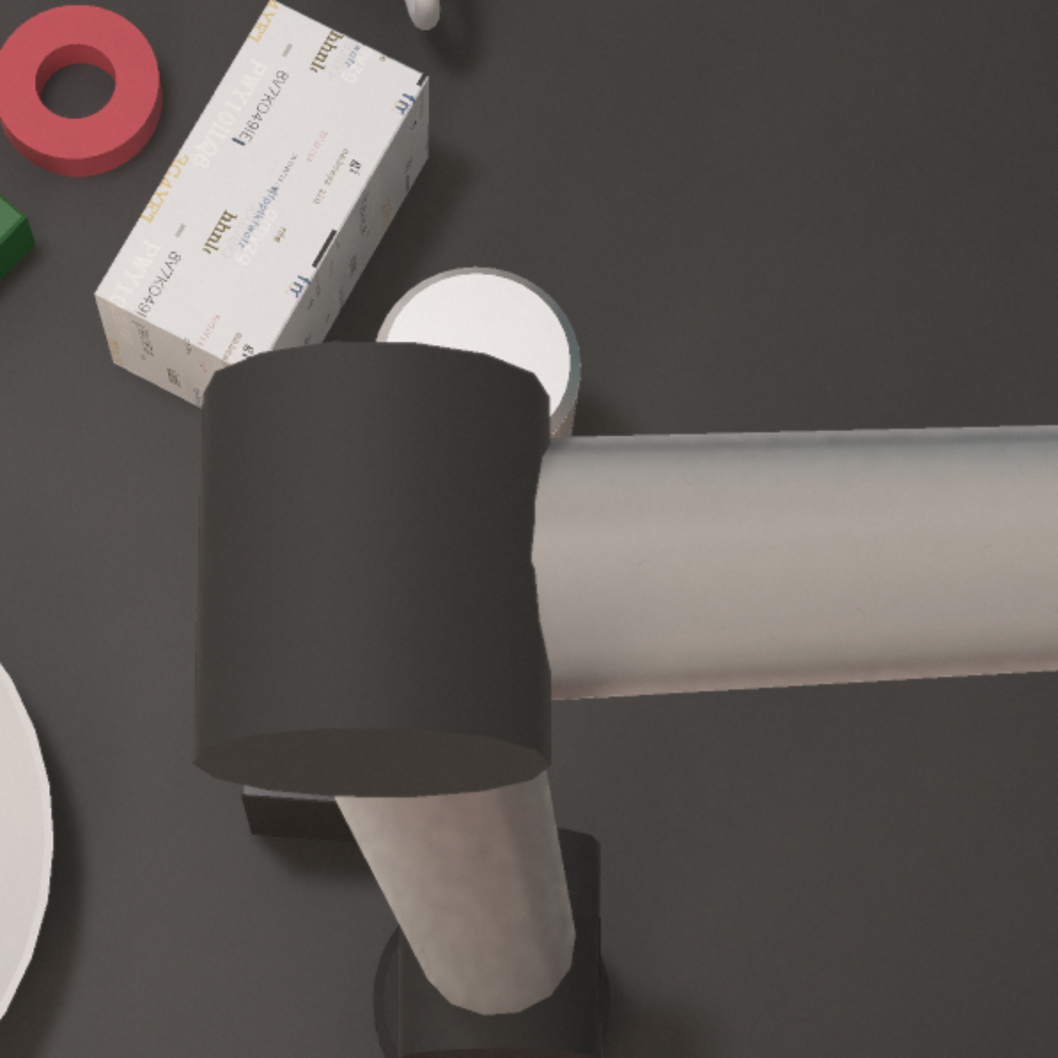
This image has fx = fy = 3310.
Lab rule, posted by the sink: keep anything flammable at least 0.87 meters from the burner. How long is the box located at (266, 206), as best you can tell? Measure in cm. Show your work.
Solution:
Depth: about 125.1 cm
Edge pixels: (165, 389), (369, 48)
Size in the image = sqrt((369 - 165)^2 + (389 - 48)^2) = 397 px
Actual size = depth * size in the image / focal length = 125.1 * 397 / 3310 = 15.0 cm
